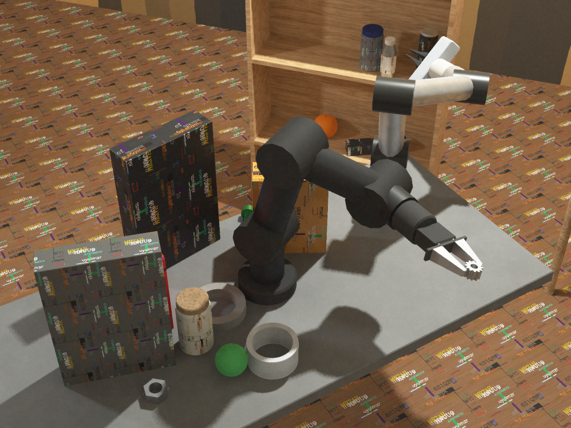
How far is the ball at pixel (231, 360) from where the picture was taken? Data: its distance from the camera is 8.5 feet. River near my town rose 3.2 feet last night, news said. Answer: The depth is 8.5 feet.
